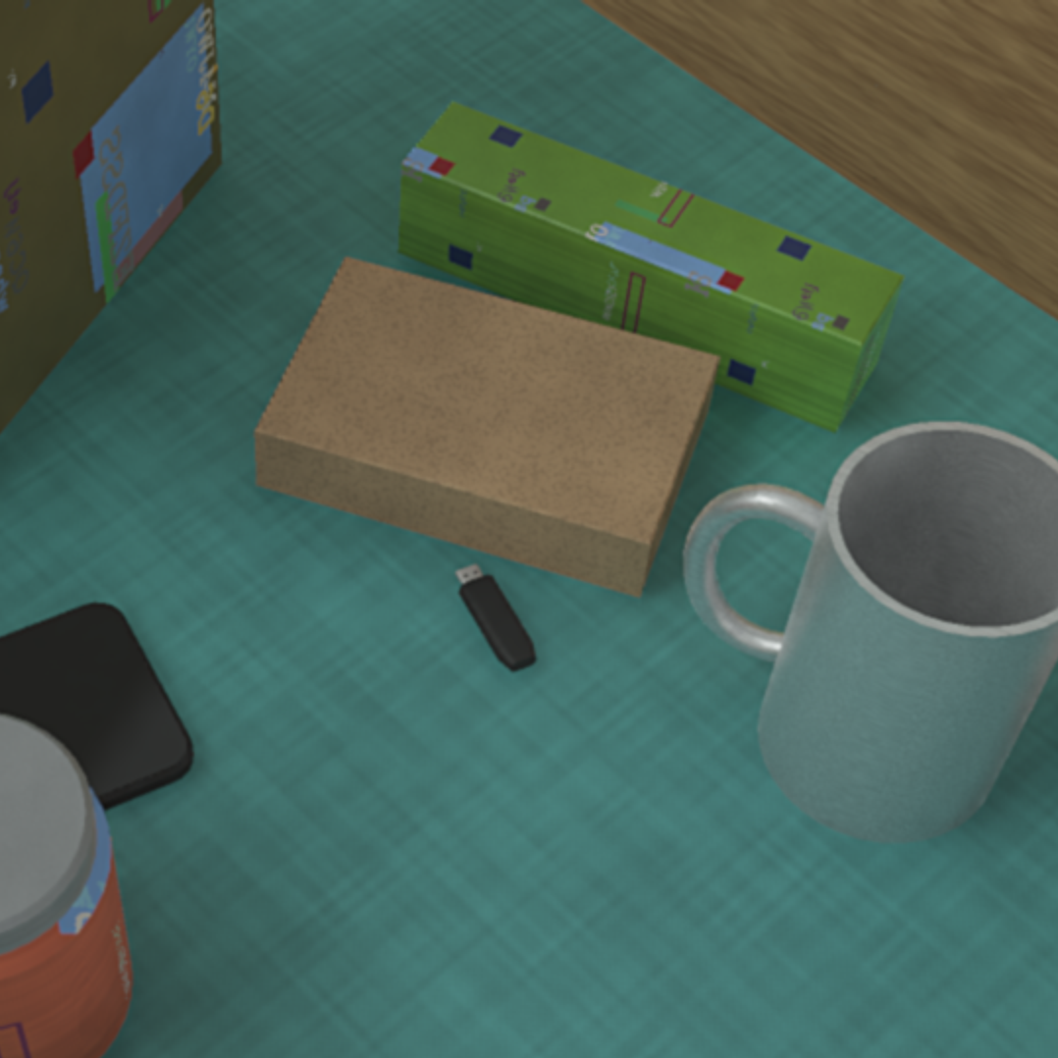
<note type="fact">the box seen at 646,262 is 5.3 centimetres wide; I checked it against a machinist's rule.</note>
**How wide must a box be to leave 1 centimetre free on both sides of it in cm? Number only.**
7.3

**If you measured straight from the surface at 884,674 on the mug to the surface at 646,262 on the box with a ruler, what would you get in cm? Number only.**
21.1

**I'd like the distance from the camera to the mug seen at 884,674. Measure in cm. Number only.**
59.1

